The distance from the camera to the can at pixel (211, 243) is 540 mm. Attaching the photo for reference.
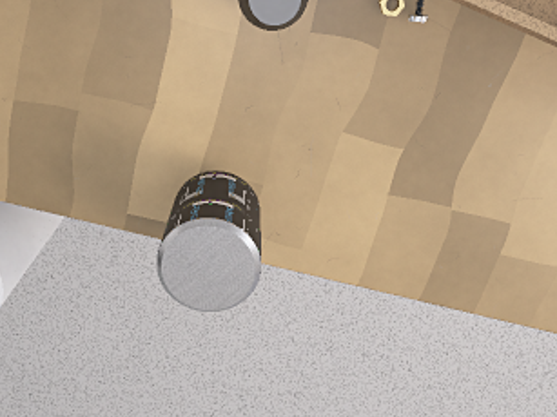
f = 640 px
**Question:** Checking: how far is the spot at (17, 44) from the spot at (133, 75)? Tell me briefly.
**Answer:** 115 mm

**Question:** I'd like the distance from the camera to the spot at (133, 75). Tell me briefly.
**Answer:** 618 mm.

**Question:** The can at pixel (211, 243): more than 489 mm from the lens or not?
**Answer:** Yes

